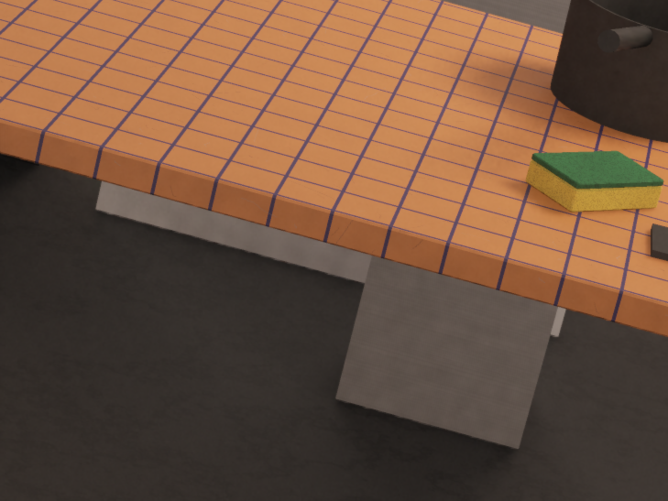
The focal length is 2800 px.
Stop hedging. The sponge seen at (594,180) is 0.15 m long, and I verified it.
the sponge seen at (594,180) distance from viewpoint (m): 3.02
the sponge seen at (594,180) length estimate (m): 0.15
